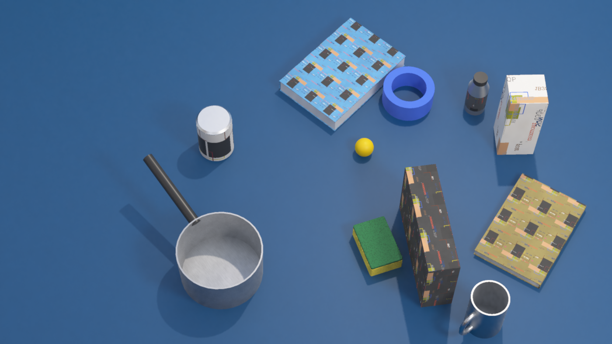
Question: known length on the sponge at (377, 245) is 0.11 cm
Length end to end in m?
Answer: That 0.11 cm doesn't fit this picture. I'd estimate 0.11m.

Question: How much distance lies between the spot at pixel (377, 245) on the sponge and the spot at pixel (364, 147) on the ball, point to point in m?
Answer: 0.24m.

